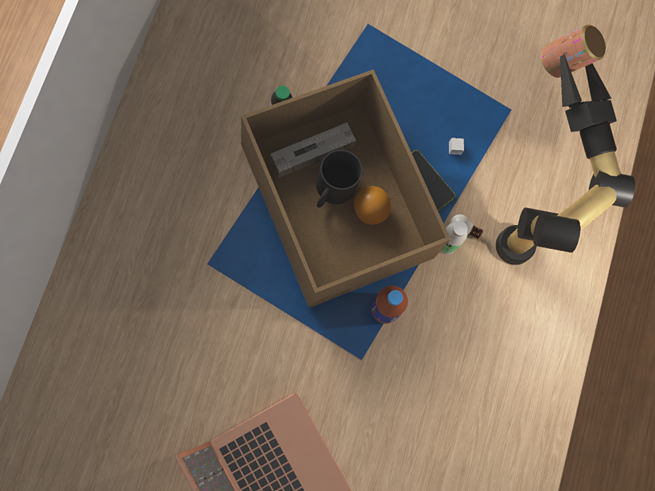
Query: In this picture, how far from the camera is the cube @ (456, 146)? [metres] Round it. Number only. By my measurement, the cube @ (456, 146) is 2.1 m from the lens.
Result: 2.1
